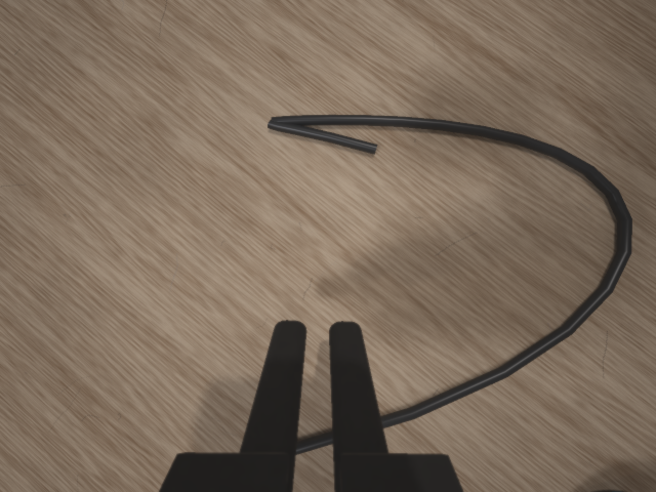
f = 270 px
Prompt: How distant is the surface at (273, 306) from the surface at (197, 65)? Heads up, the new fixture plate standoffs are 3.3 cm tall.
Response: As the crow flies, the surface at (197, 65) to the surface at (273, 306) is 14.2 cm.

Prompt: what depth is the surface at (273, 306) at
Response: Seen from the camera, the surface at (273, 306) lies at a depth of 14.4 cm.

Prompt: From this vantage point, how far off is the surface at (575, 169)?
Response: Relative to the camera, the surface at (575, 169) sits at a depth of 14.3 cm.

